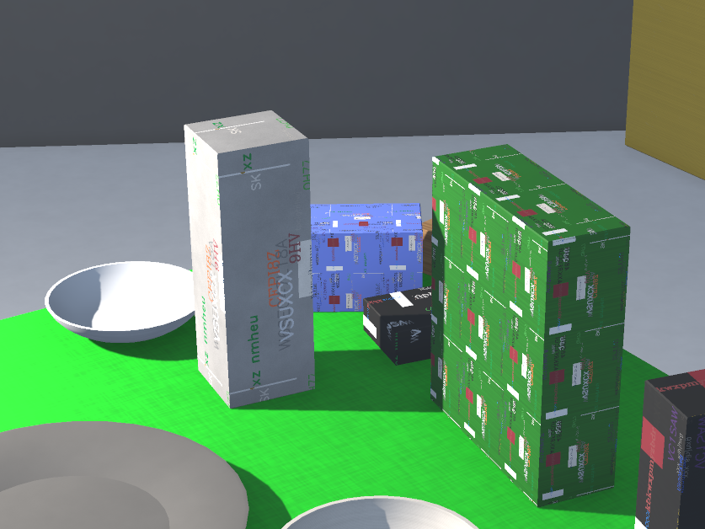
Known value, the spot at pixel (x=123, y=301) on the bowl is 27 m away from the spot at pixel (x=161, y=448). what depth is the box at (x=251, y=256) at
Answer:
122.5 cm.
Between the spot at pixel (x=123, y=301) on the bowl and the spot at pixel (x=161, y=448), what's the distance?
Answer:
27 m can't be right. It looks like about 26.7 cm.
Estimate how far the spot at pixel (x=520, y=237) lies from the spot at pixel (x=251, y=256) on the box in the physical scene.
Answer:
22.7 cm.
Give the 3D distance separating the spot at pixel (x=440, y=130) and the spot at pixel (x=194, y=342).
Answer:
302.8 cm.
